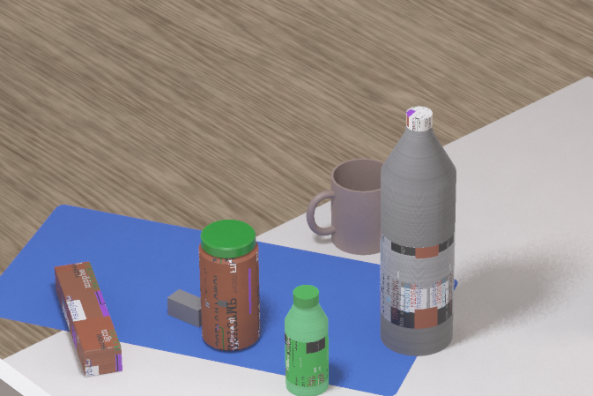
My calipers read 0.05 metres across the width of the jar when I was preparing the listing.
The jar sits 2.33 metres from the camera.
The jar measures 0.05 metres across.
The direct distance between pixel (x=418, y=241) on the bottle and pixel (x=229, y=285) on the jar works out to 0.17 metres.
